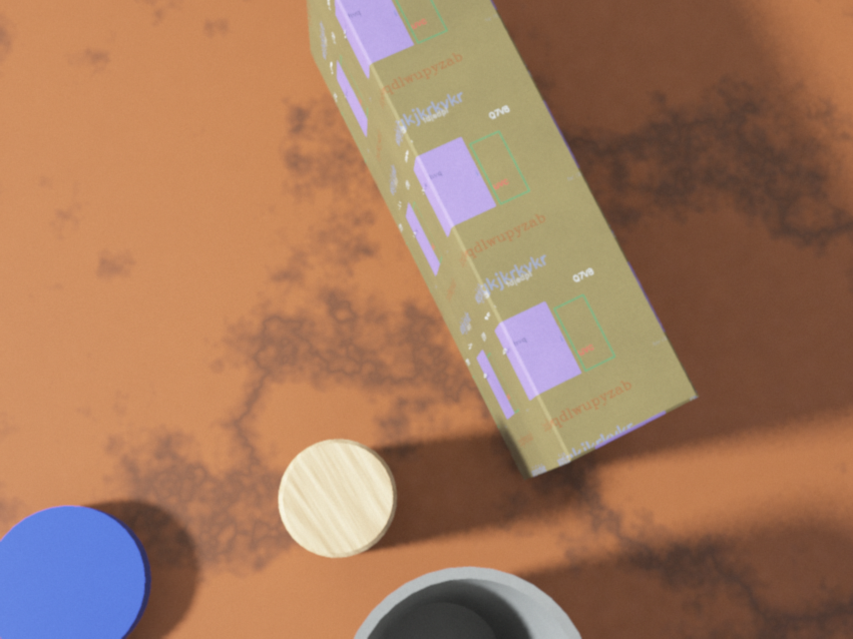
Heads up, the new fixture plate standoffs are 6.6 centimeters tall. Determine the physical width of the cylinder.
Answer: 3.4 centimeters
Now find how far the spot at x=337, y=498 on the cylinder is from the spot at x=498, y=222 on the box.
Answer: 9.3 centimeters
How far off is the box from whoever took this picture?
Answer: 35.1 centimeters
